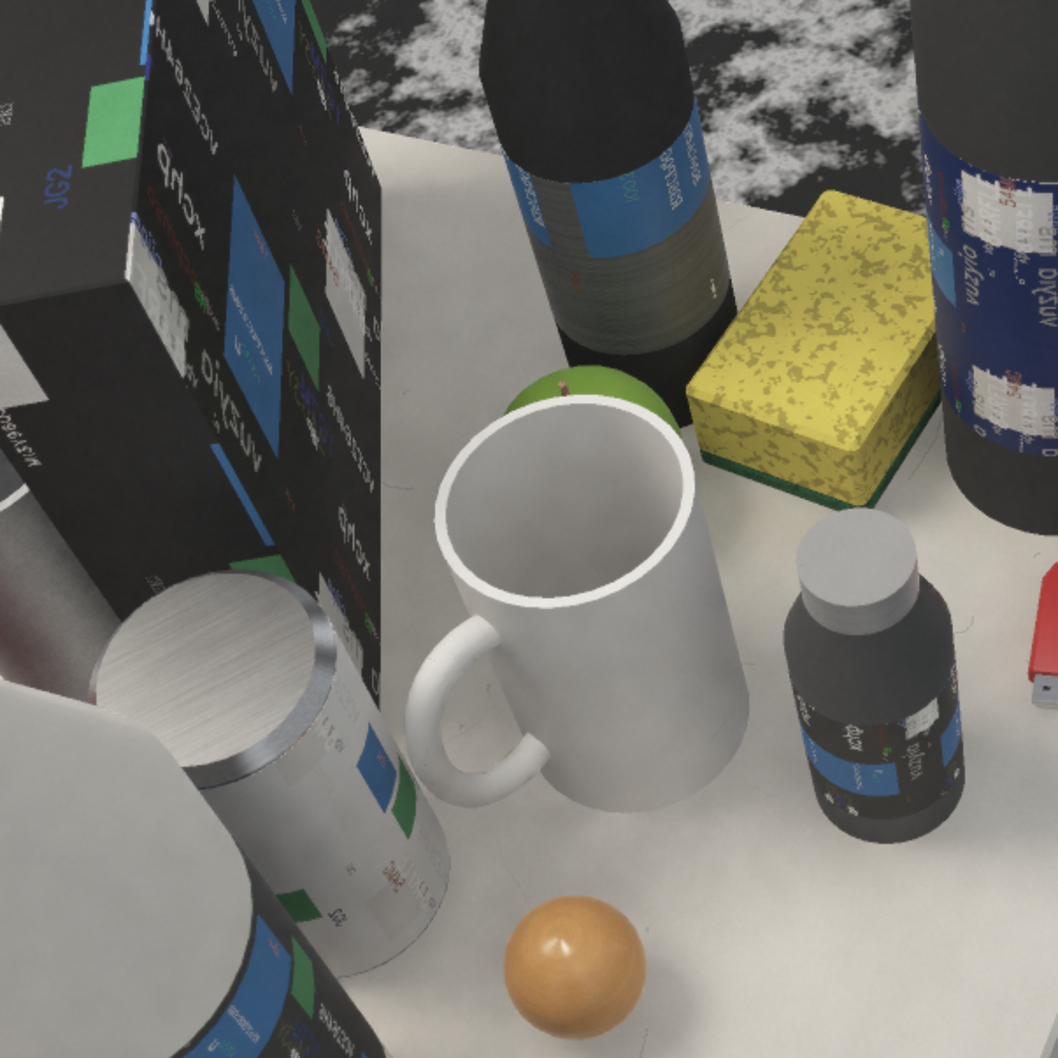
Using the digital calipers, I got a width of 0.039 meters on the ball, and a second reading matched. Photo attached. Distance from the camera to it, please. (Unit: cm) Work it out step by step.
True span = 3.9 cm (your figure)
Endpoints: (504, 967), (646, 967)
Span in the image = 646 - 504 = 142 px
Focal length ~ 2030 px
Distance from the camera = focal length * true span / span in the image = 2030 * 3.9 / 142 = 55.8 cm
